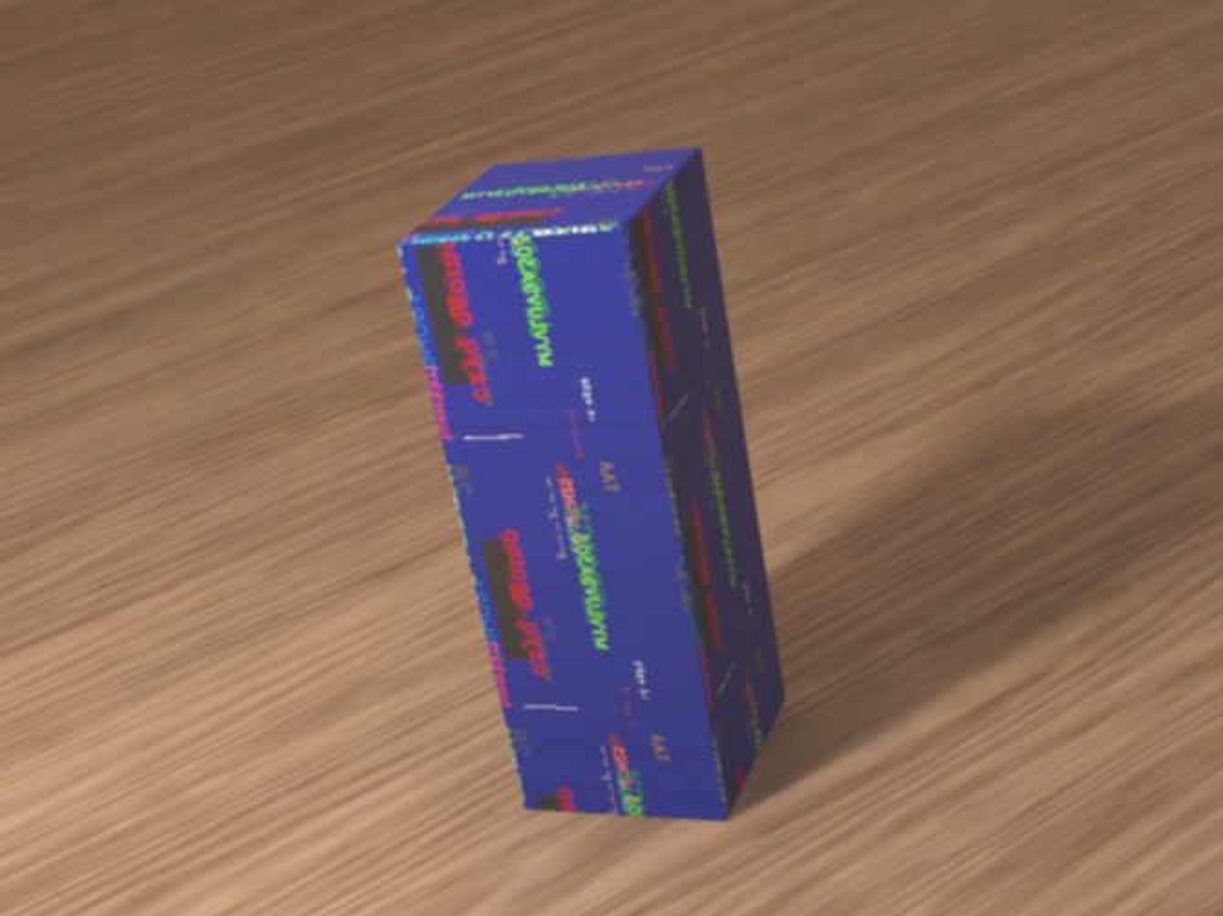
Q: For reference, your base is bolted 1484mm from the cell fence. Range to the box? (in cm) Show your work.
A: Physical size ≈ 20.4 cm
Edges: (544, 161), (644, 815)
Size in pixels = √((644 - 544)² + (815 - 161)²) = 662 px
Focal length ≈ 1950 px
Distance from the camera = focal length · physical size / size in pixels = 1950 · 20.4 / 662 = 60.1 cm
